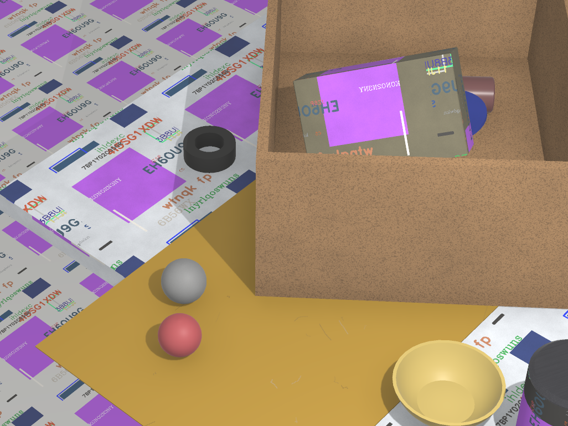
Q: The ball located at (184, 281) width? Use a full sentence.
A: The ball located at (184, 281) measures 4 cm across.
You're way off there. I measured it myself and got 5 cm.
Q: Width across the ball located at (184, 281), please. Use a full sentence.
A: Edge to edge, the ball located at (184, 281) spans 5 cm.
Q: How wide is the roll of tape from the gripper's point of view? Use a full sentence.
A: The roll of tape measures 7 cm across.
